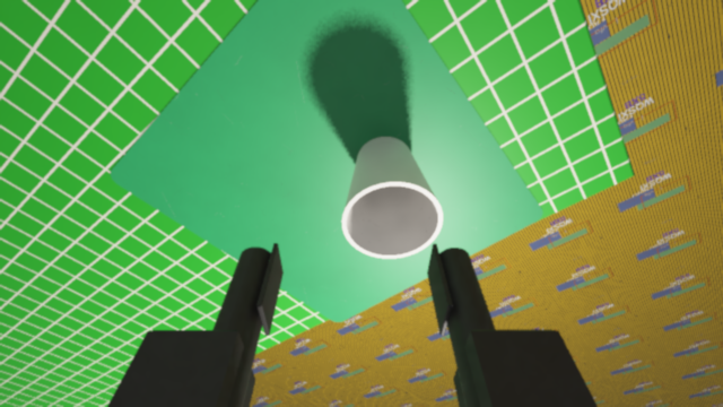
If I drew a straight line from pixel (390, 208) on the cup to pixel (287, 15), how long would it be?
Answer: around 6.5 inches
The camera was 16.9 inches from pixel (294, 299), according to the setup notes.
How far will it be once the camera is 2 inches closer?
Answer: 14.9 inches
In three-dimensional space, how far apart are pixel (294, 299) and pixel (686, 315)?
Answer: around 96.6 inches
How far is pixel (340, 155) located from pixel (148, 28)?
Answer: around 6.5 inches
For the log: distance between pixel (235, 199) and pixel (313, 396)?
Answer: around 100.4 inches
